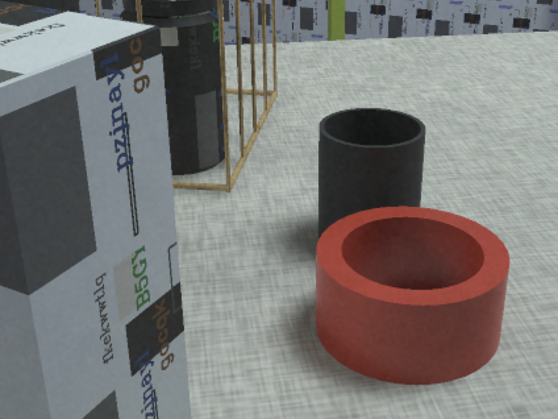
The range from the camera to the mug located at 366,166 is 48.7 centimeters.
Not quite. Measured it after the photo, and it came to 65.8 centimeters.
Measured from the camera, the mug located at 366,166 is 65.8 centimeters away.
